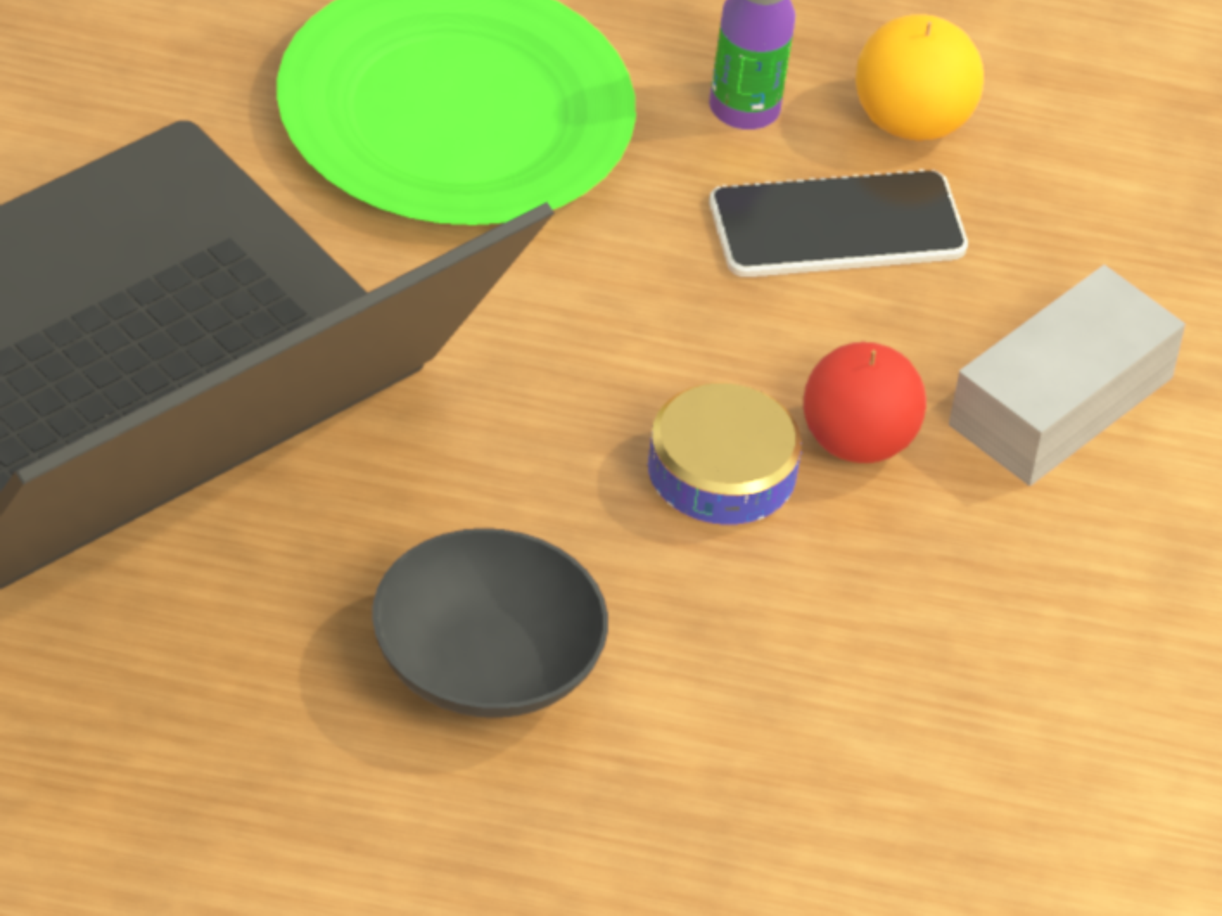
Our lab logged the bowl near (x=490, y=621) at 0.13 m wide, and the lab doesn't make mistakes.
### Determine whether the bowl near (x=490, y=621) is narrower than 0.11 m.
No

